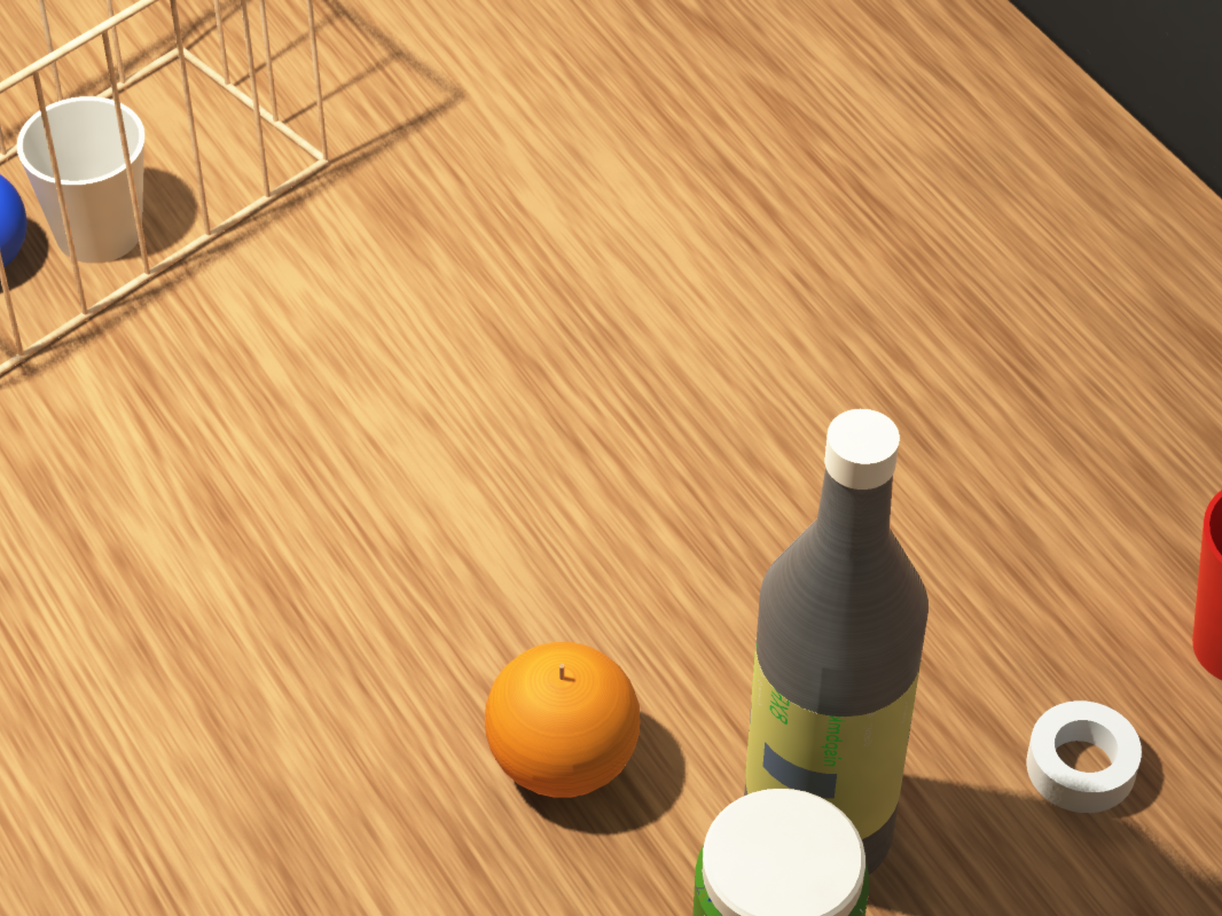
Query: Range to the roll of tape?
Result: 1.38 m
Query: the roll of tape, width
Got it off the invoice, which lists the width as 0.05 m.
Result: 0.05 m
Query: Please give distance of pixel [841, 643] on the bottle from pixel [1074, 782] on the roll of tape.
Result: 0.21 m
